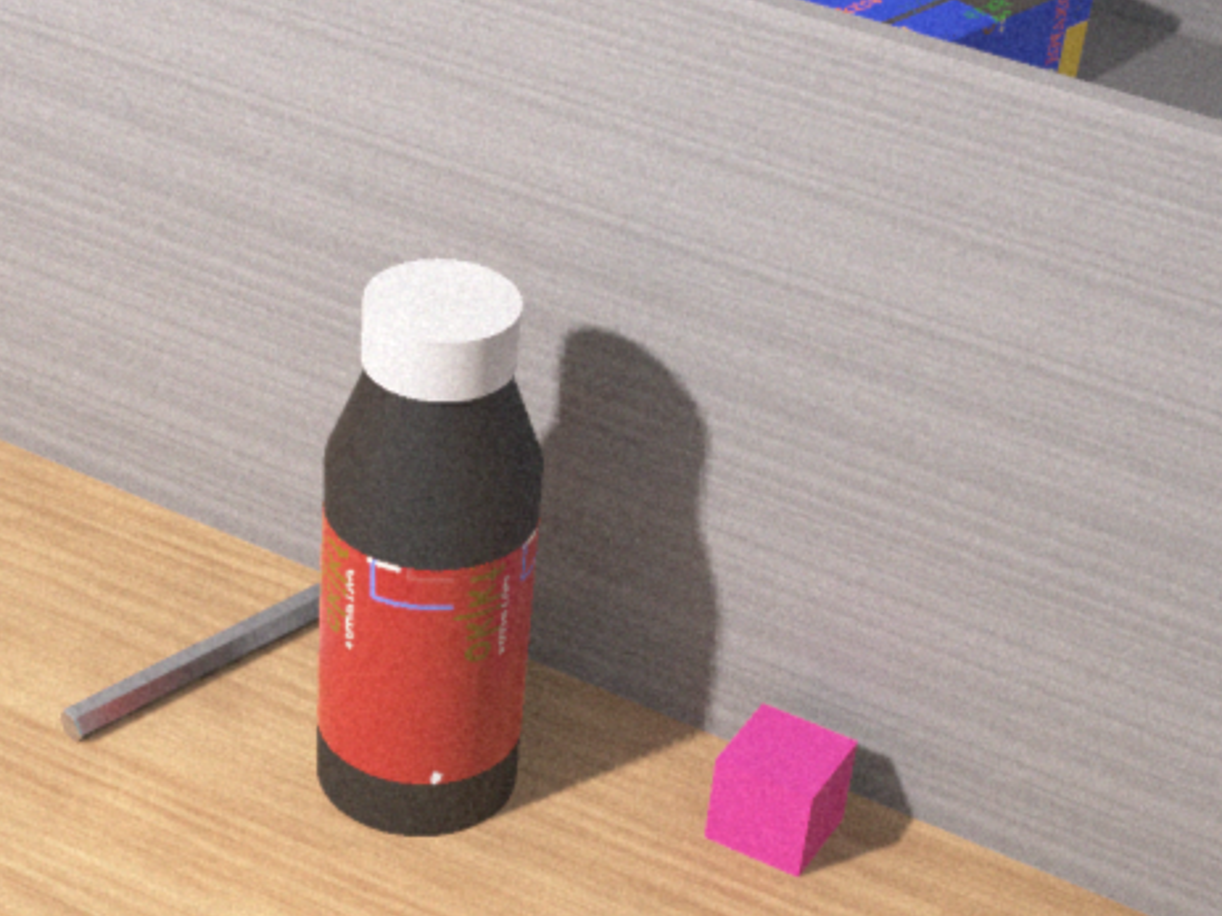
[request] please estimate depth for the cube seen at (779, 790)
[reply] Approximately 55.3 centimetres.
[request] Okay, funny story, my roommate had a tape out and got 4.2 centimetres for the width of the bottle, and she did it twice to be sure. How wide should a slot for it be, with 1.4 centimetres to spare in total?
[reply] 5.6 centimetres.
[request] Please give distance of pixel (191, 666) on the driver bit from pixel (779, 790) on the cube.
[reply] Approximately 13.4 centimetres.
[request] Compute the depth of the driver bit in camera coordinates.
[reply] Approximately 59.8 centimetres.
